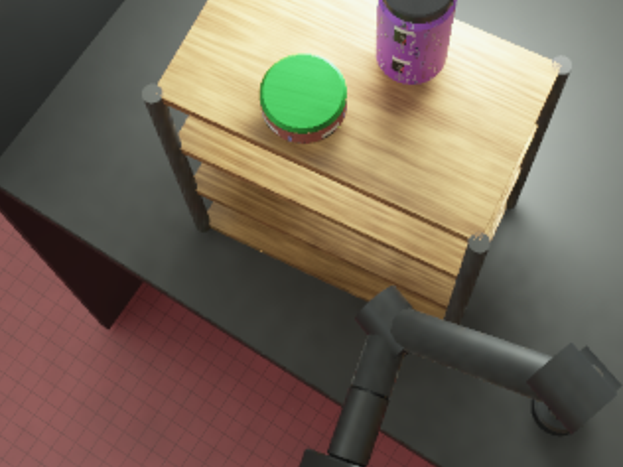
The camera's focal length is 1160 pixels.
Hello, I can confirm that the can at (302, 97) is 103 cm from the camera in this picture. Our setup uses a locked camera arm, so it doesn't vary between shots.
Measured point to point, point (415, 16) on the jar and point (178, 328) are 140 cm apart.
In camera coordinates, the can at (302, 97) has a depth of 103 cm.
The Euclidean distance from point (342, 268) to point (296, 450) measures 85 cm.
